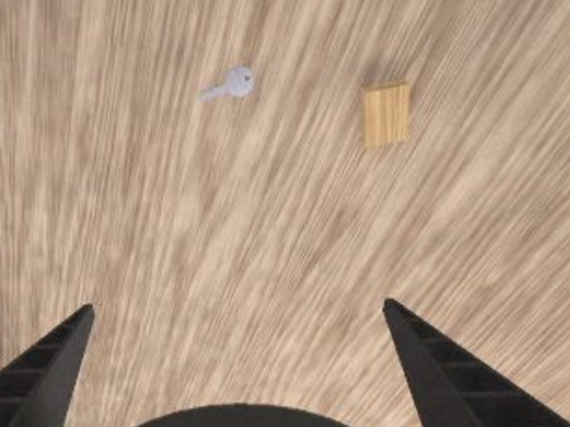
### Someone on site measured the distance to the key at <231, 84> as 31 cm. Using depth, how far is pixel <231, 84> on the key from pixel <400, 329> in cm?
24 cm

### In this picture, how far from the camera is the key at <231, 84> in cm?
31 cm

